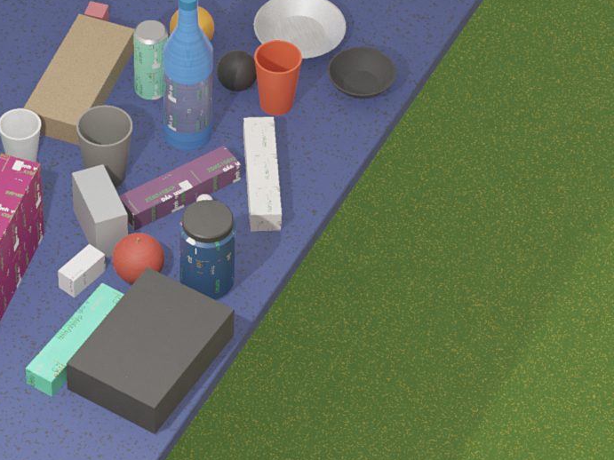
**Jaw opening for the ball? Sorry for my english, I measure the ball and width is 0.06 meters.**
0.06 meters

